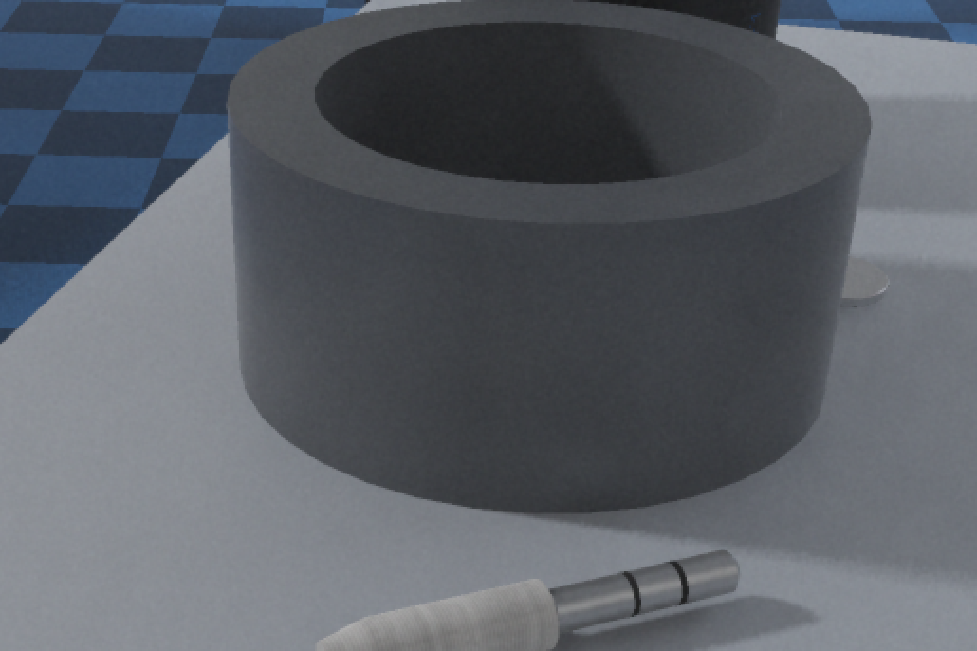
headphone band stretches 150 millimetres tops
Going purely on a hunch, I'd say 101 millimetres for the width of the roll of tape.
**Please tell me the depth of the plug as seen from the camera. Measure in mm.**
around 230 millimetres

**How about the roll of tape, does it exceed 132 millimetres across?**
no

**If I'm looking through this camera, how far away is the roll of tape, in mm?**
around 244 millimetres

